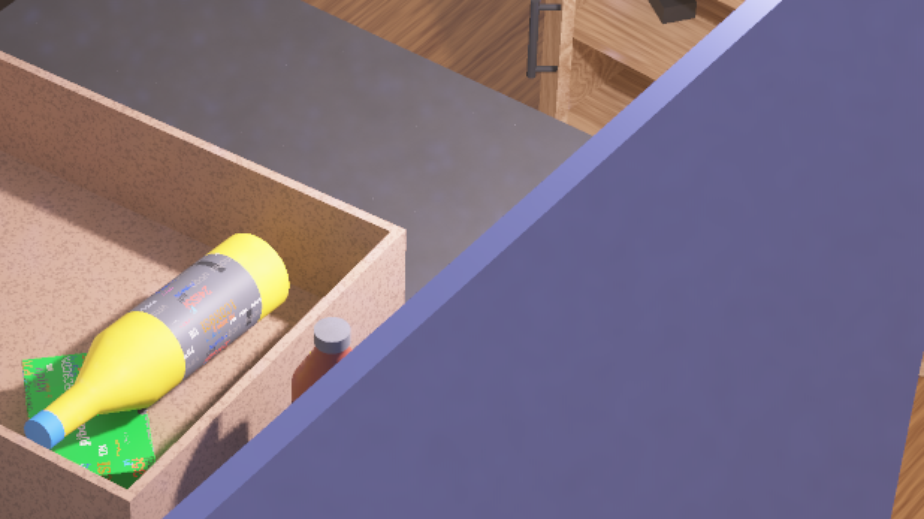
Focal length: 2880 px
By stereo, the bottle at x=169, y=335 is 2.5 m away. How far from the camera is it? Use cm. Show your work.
Distance: about 250.0 cm (from the question)
Answer: 250.0 cm
